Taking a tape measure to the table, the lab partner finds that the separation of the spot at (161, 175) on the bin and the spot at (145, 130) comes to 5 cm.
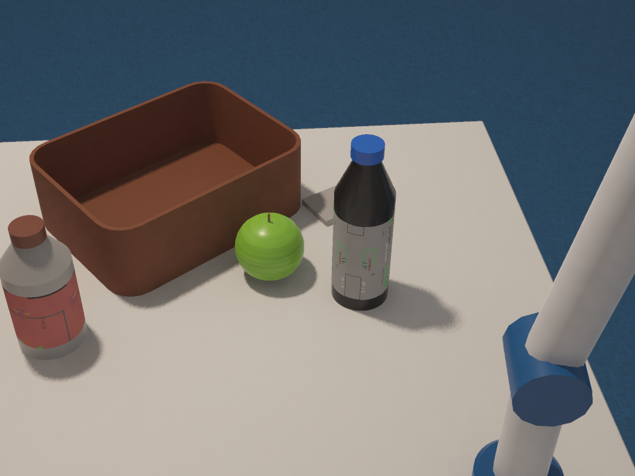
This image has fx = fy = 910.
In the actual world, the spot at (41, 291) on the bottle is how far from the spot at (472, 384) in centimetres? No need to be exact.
I get 36 cm.
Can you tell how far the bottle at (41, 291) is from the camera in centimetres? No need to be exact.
72 cm from the camera.
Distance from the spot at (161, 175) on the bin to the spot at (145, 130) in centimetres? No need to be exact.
I get 5 cm.
